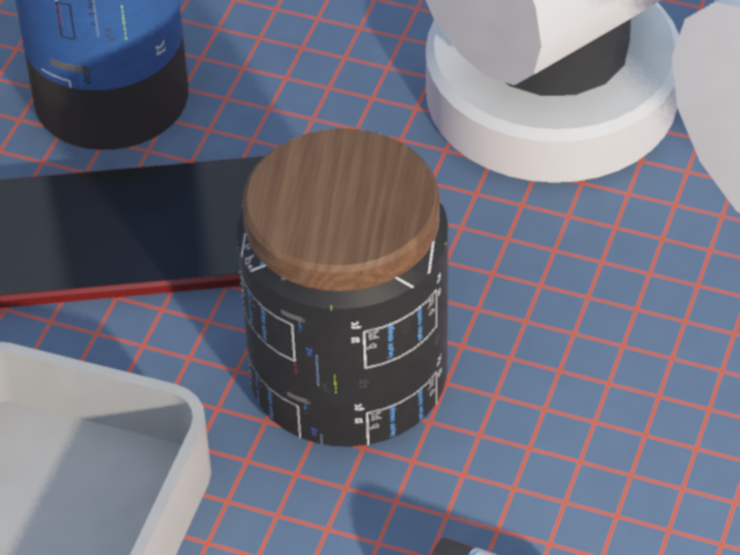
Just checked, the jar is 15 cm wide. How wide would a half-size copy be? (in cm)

7.5

